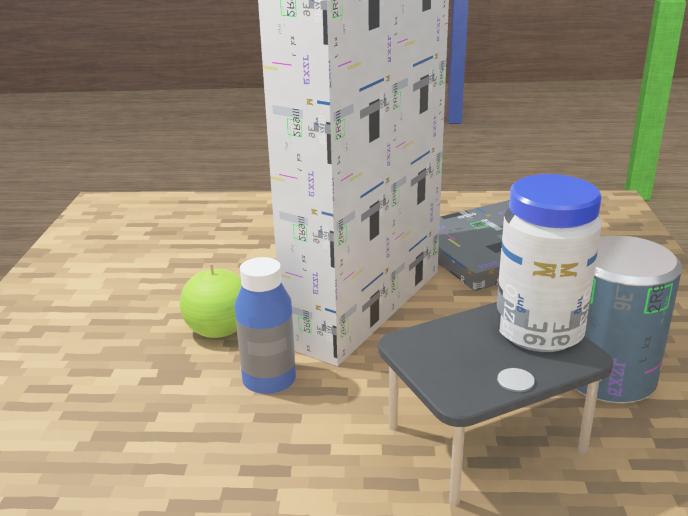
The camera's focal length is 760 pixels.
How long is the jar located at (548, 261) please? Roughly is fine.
The overall length of the jar located at (548, 261) works out to 12 cm.
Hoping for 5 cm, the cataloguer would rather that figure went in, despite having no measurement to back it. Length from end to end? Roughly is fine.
The true length of the jar located at (548, 261), not its pixel size, is 12 cm.
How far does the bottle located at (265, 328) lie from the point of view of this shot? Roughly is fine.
The camera is separated from the bottle located at (265, 328) by 57 cm.
